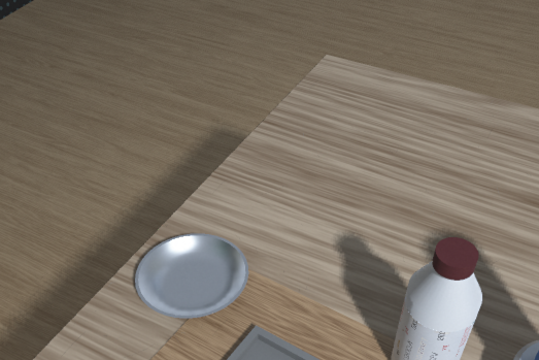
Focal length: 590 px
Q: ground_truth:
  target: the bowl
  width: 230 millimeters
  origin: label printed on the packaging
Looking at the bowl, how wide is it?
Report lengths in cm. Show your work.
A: True size ≈ 23.0 cm (from the question)
No estimate is needed, so the answer is 23.0 cm.
